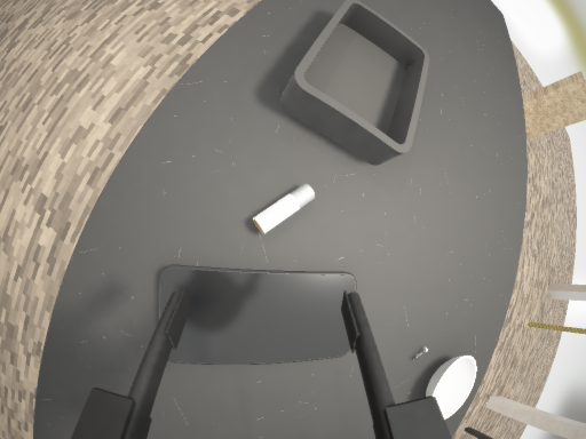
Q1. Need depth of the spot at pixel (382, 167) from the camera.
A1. approximately 24.2 cm

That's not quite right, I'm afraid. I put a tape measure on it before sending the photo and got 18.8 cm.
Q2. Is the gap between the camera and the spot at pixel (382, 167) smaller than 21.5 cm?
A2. yes

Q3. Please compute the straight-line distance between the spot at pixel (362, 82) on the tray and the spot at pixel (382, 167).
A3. approximately 7.3 cm

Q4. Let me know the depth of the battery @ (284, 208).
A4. approximately 15 cm

